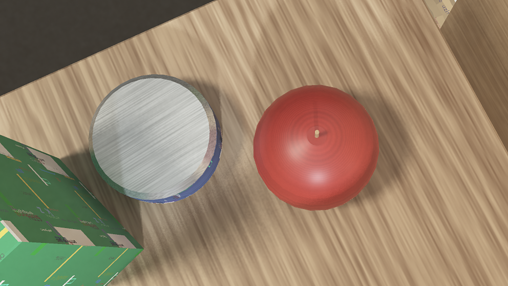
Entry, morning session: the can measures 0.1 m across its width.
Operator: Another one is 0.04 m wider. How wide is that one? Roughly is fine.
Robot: 0.14 m
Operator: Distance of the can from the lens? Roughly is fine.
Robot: 0.46 m
